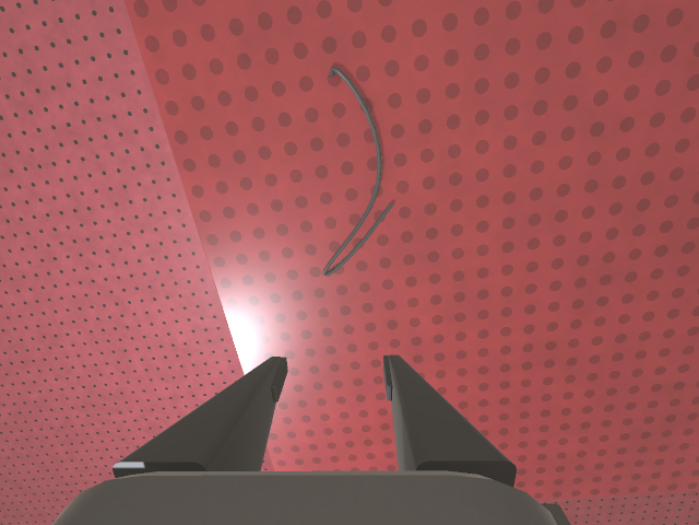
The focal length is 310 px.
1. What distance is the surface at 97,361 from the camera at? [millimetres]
1438 millimetres
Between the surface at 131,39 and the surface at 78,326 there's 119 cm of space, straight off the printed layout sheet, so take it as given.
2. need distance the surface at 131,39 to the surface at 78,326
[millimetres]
1190 millimetres
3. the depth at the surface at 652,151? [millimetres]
330 millimetres
